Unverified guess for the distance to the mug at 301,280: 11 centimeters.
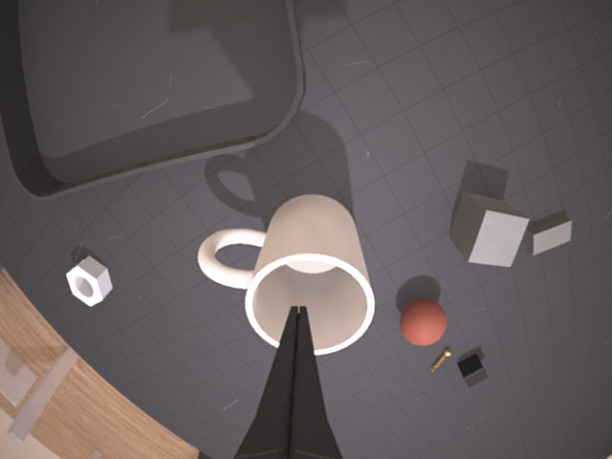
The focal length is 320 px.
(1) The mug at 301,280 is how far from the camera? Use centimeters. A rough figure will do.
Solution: Looks like 24 centimeters.
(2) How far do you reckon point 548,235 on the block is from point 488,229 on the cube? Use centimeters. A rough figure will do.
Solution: roughly 9 centimeters
